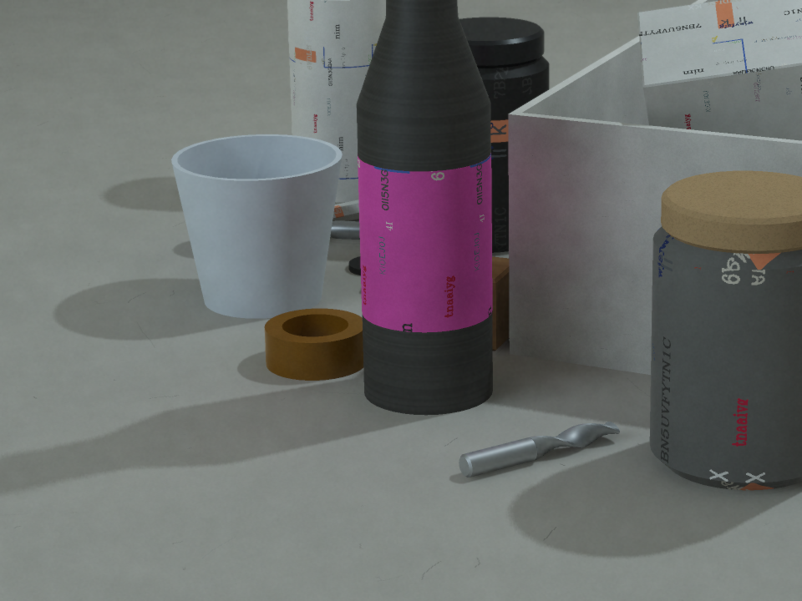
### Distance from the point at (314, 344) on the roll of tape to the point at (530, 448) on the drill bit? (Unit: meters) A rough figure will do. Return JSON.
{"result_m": 0.14}

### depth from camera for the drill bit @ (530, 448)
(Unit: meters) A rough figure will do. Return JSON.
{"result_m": 0.99}

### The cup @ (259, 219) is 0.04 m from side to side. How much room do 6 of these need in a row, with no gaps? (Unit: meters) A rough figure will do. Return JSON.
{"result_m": 0.24}

